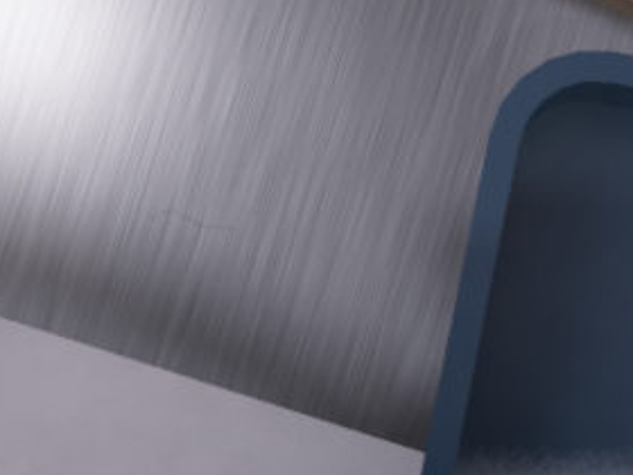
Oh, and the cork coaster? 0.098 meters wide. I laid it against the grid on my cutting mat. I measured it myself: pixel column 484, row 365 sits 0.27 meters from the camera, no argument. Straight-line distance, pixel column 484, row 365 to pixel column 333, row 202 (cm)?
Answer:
6.5 centimeters.
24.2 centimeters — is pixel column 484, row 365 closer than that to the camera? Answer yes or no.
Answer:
No.
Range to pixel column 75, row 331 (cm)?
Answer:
29.4 centimeters.
